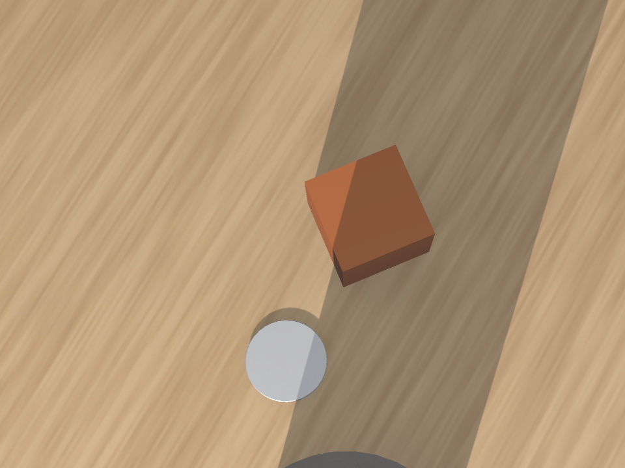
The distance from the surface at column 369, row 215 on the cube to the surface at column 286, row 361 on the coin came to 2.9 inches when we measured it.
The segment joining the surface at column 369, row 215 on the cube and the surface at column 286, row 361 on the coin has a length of 2.9 inches.
